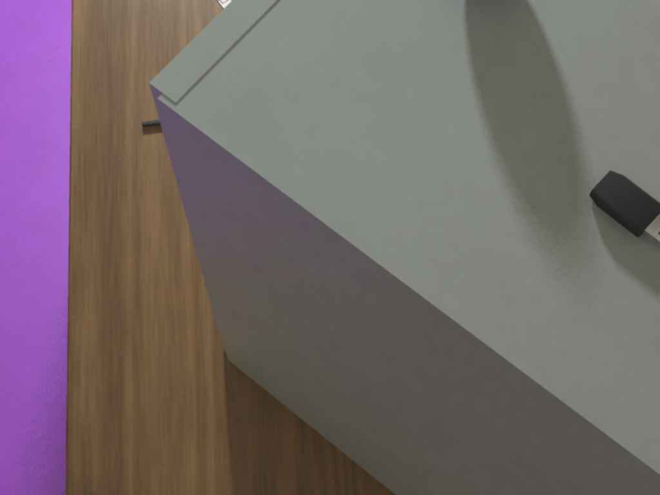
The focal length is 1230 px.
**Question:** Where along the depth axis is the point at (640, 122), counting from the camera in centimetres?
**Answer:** 56.8

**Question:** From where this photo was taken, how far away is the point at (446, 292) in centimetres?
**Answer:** 53.6

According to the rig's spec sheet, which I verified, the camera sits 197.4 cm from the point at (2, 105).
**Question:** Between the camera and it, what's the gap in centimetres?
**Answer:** 197.4

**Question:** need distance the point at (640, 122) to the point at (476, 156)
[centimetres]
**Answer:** 7.8

